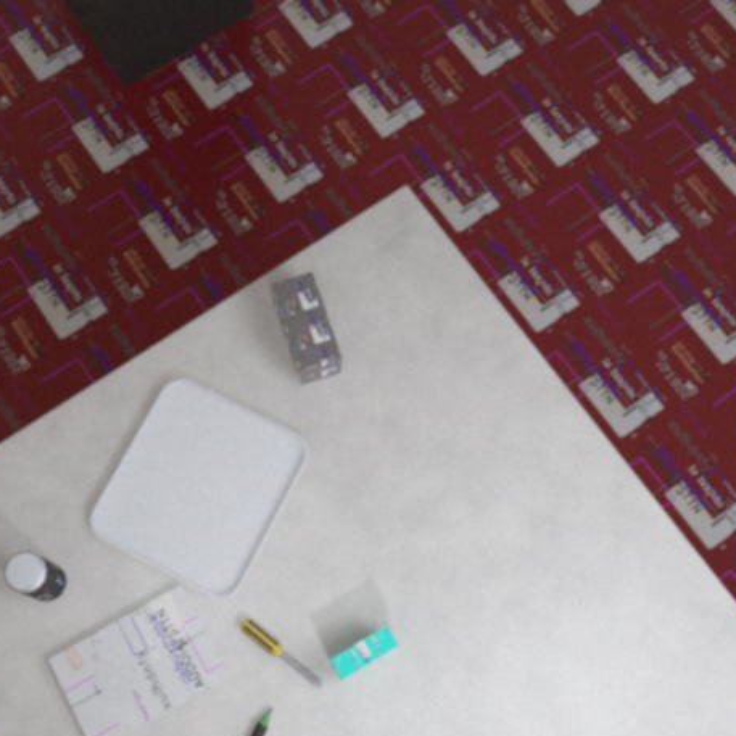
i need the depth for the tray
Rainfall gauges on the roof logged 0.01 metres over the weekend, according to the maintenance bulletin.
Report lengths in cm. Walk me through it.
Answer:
Real size ≈ 23.5 cm
Edges: (127, 449), (272, 526)
Apparent size = √((272 − 127)² + (526 − 449)²) = 164 px
Focal length ≈ 1080 px
Depth = focal length × real size / apparent size = 1080 × 23.5 / 164 = 154.8 cm
